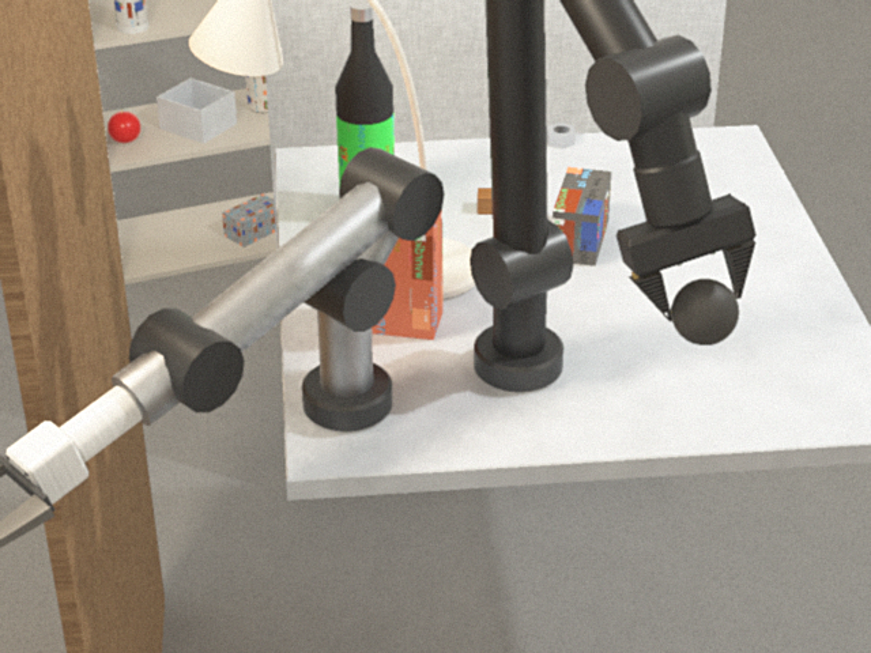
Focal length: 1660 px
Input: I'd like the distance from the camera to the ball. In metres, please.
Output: 1.6 m
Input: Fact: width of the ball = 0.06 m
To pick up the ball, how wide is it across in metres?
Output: 0.06 m
